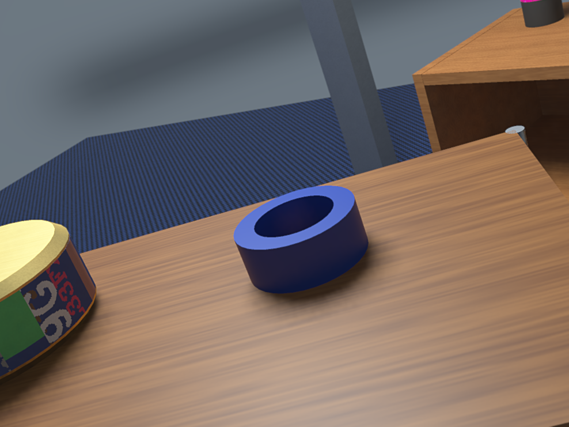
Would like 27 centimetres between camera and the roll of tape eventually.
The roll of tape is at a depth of 25 centimetres.
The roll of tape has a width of 5 centimetres.
